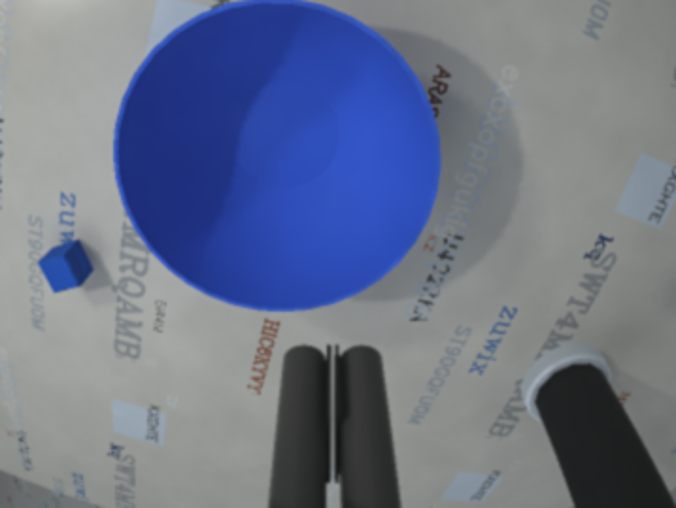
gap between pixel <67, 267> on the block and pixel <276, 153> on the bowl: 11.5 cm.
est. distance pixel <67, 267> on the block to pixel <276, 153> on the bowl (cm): 11.5
